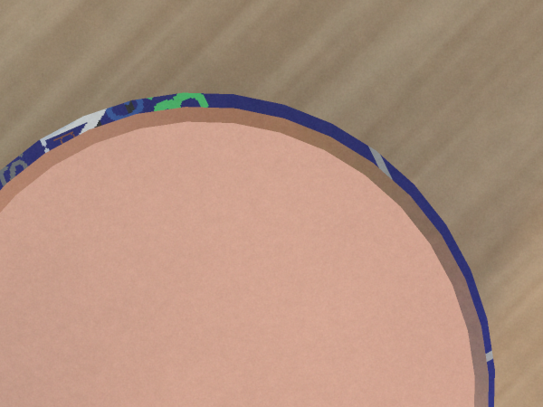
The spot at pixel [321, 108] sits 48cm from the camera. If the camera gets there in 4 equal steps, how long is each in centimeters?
12cm

